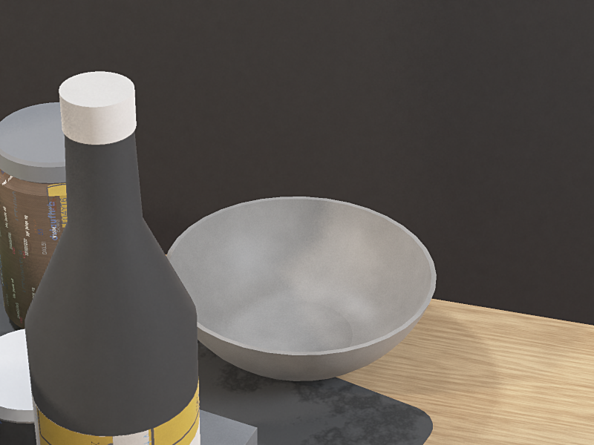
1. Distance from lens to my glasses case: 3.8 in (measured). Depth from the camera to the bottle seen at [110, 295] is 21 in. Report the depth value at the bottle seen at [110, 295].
21 in.
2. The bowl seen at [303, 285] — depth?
Around 33.7 in.
